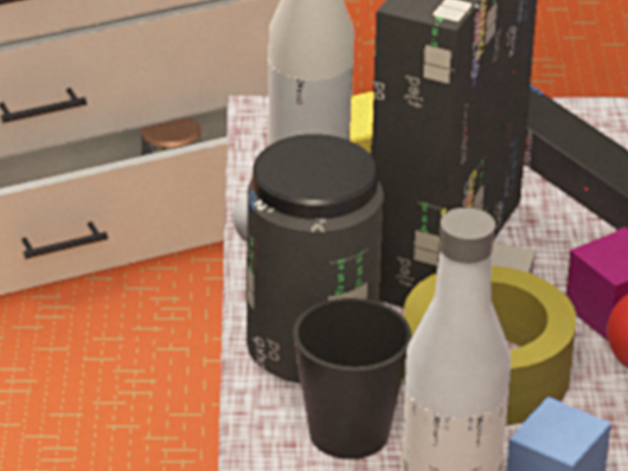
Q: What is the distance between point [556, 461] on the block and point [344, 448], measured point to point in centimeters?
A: 14 cm
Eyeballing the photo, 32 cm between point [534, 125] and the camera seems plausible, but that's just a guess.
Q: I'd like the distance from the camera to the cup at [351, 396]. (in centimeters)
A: 151 cm
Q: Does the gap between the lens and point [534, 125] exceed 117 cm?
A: yes
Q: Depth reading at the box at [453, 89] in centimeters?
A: 157 cm
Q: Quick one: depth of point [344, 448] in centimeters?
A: 155 cm
